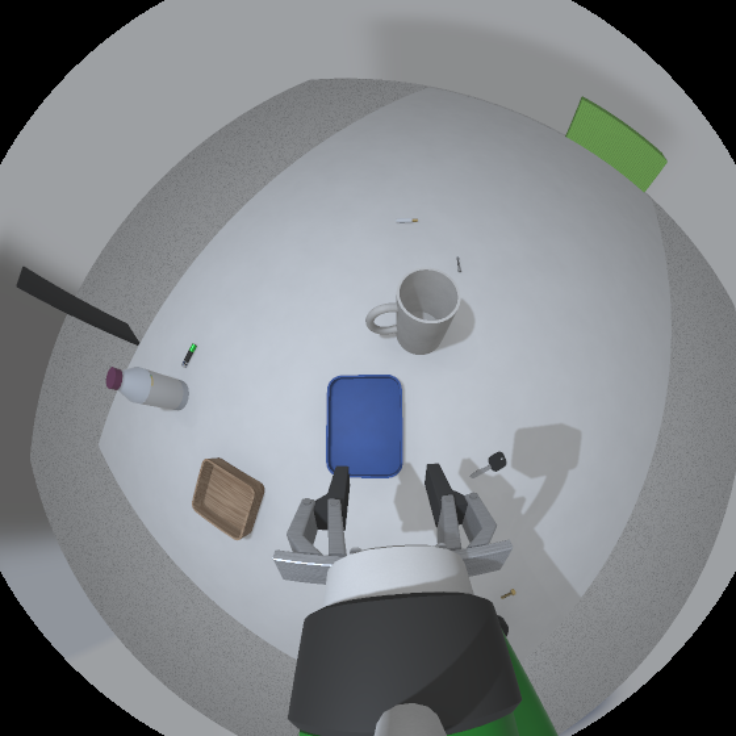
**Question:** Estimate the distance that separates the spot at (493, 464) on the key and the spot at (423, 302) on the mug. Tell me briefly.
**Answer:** About 234 millimetres, straight-line.

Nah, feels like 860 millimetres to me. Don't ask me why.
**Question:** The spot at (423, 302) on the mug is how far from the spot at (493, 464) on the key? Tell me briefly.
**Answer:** Close to 234 millimetres.

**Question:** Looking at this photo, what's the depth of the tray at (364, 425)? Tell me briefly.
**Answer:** About 332 millimetres.

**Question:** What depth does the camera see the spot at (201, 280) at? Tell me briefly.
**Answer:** Roughly 426 millimetres.

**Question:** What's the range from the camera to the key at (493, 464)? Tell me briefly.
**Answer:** Somewhere near 302 millimetres.

